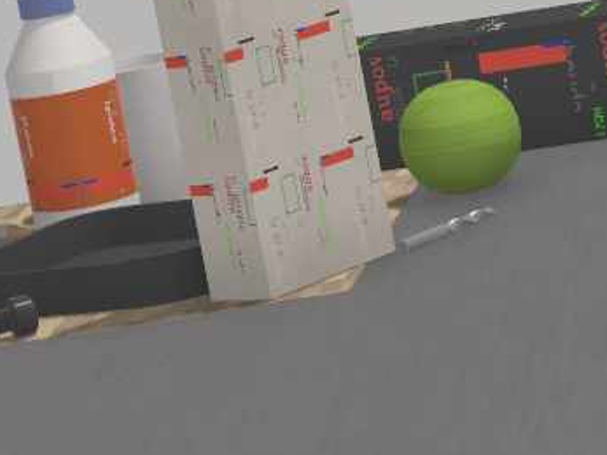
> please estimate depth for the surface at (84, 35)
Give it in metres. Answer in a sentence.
The surface at (84, 35) has a depth from the camera of 2.03 metres.
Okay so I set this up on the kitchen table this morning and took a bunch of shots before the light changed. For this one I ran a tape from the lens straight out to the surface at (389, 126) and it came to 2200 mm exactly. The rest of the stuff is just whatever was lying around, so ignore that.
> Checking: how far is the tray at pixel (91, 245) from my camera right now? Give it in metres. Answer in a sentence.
The depth of the tray at pixel (91, 245) is 2.1 metres.
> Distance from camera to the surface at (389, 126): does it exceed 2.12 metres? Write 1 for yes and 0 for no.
1
